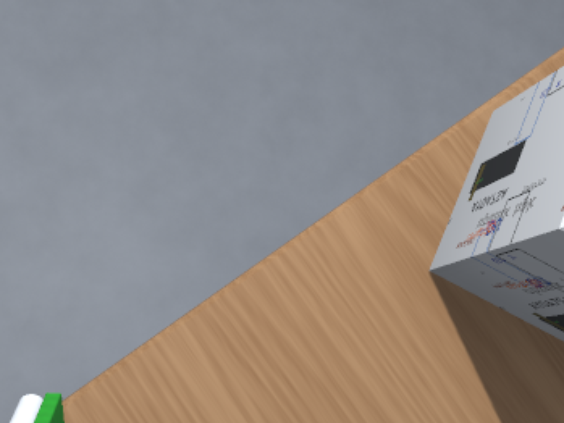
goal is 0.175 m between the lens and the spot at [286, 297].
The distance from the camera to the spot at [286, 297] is 0.28 m.
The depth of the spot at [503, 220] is 0.252 m.
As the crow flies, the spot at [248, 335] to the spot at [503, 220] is 0.086 m.
